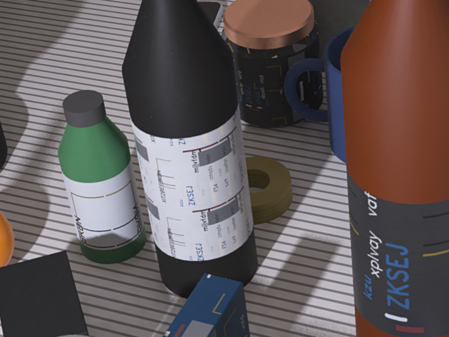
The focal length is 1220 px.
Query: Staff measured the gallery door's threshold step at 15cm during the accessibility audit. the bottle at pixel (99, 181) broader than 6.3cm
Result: No
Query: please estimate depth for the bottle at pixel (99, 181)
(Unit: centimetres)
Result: 90.2
